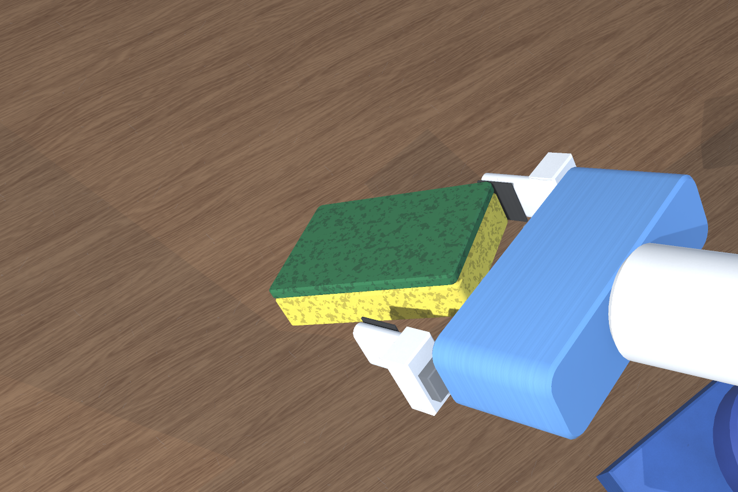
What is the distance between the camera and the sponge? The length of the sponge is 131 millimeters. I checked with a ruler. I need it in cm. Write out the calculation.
Physical span = 13.1 cm (given)
Endpoints: (276, 276), (498, 244)
Span in pixels = √((498 − 276)² + (276 − 244)²) = 224 px
Focal length ≈ 920 px
Distance = focal length × physical span / span in pixels = 920 × 13.1 / 224 = 53.8 cm
